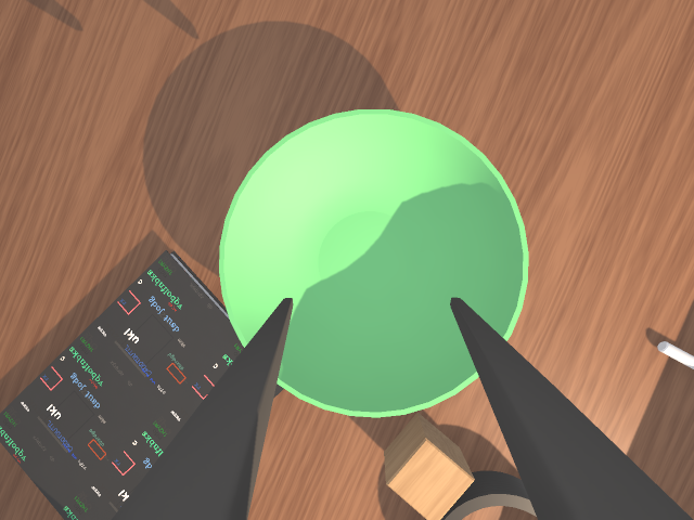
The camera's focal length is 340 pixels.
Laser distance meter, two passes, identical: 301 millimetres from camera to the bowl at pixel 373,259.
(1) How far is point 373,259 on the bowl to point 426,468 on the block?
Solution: 168 millimetres
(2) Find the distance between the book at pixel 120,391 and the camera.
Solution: 308 millimetres
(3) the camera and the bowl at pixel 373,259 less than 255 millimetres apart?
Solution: No
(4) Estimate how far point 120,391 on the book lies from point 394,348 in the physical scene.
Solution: 250 millimetres
